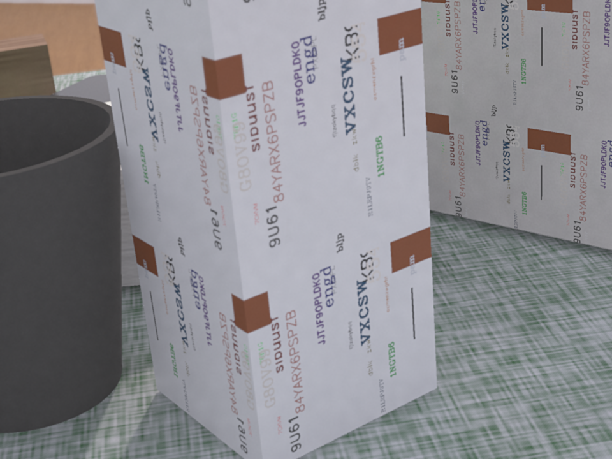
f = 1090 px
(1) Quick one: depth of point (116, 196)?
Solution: about 337 millimetres
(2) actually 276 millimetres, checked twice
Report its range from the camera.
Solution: 276 millimetres
